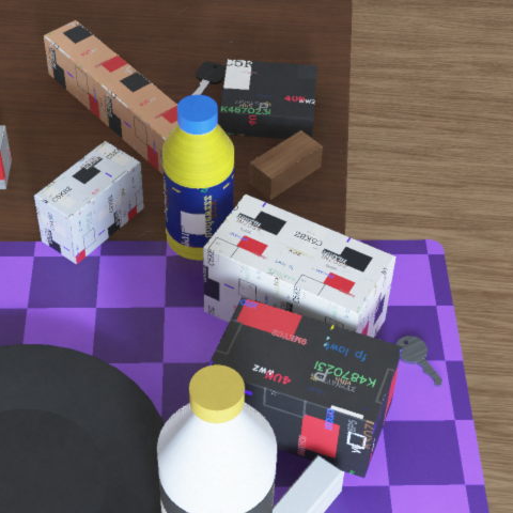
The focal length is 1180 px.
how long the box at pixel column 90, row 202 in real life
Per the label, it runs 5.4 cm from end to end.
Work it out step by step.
Real span = 5.4 cm (from the question)
So the length is 5.4 cm.
